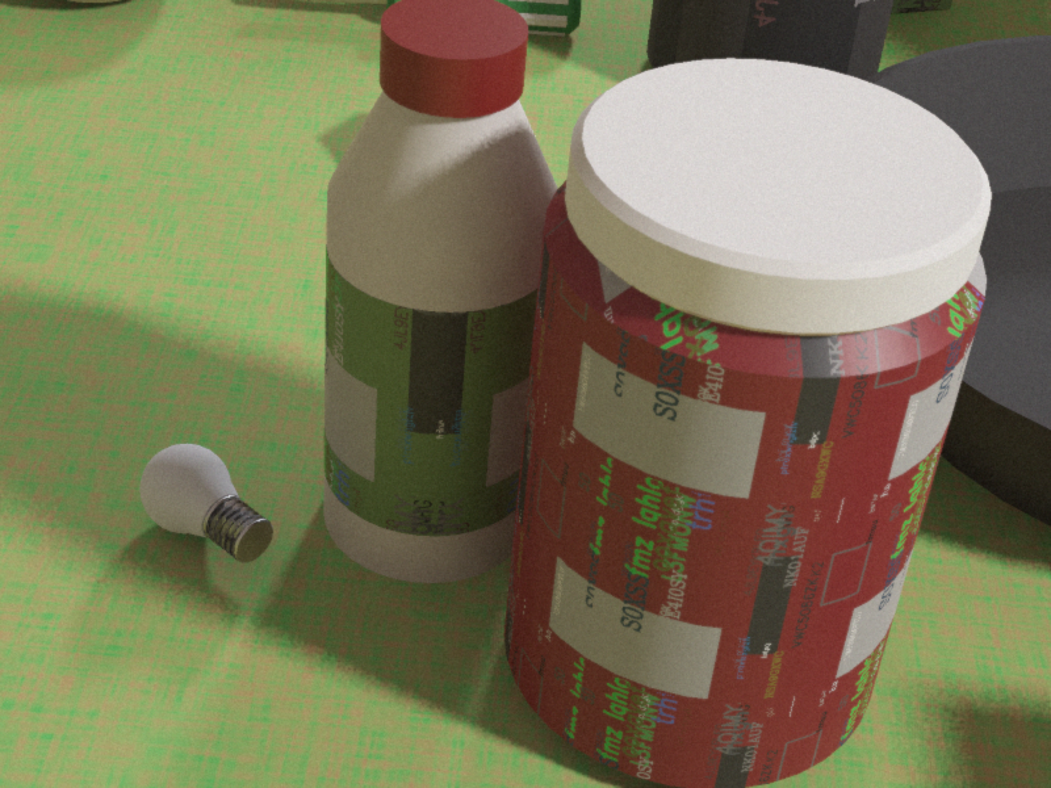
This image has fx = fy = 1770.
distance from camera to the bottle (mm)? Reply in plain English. Its depth is about 370 mm.
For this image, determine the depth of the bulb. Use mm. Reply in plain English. Estimated at 412 mm.
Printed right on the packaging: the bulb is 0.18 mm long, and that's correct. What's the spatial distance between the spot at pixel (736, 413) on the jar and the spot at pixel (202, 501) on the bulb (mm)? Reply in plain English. Around 154 mm, point to point.
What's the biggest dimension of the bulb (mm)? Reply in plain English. I think there's been a mix-up: it looks like 34 mm, not 0.18 mm.
